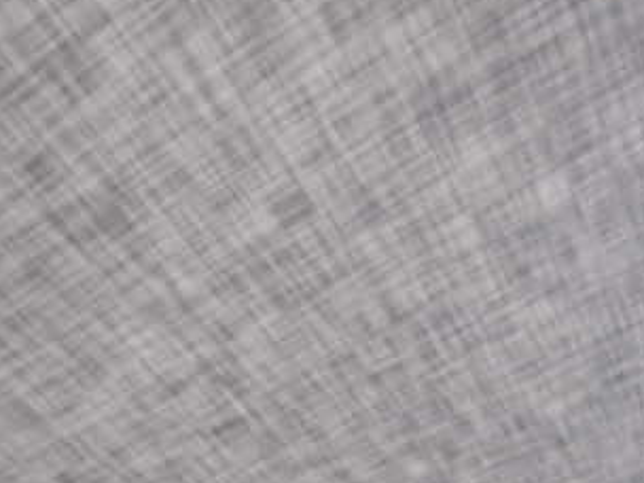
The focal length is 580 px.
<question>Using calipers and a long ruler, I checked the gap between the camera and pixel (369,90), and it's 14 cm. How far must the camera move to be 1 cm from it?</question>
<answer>13 cm</answer>
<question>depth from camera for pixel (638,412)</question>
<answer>21.9 cm</answer>
